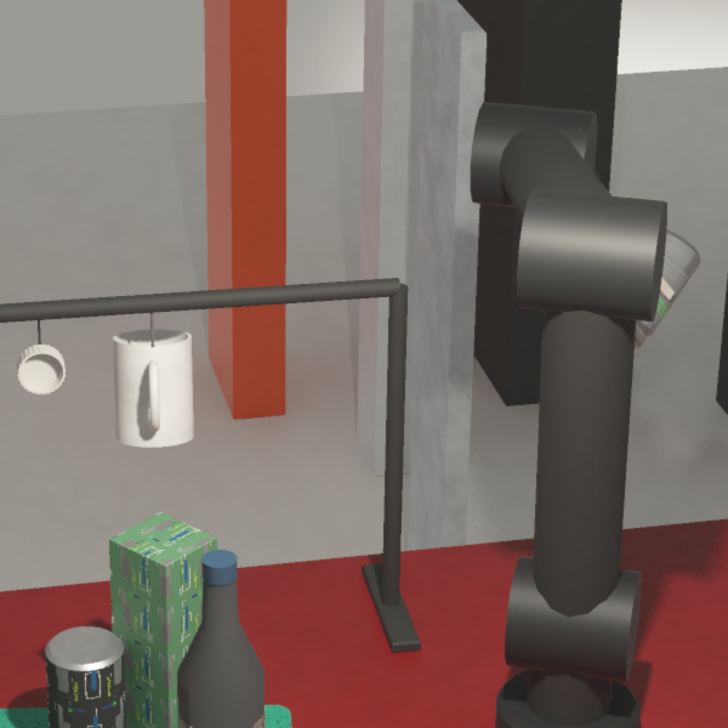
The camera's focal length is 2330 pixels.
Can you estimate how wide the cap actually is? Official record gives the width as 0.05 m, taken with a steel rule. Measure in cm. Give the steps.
True size ≈ 5.0 cm (given)
No estimate is needed, so the answer is 5.0 cm.
